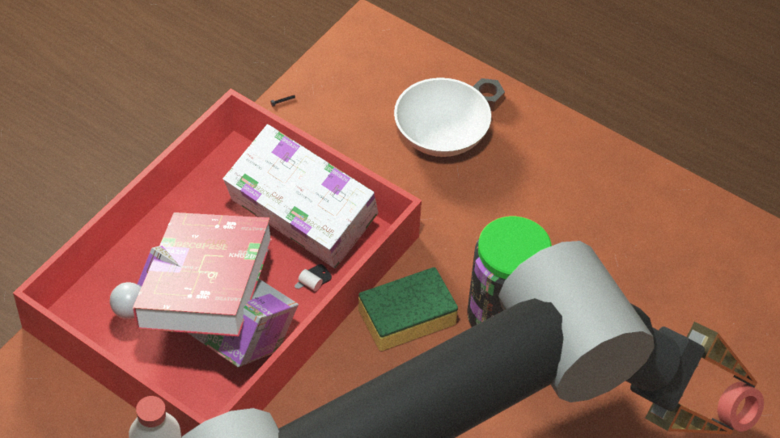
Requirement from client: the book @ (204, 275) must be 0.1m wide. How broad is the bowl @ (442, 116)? 0.12m
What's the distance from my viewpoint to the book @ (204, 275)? 1.86m
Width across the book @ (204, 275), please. 0.12m
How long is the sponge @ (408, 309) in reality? 0.11m
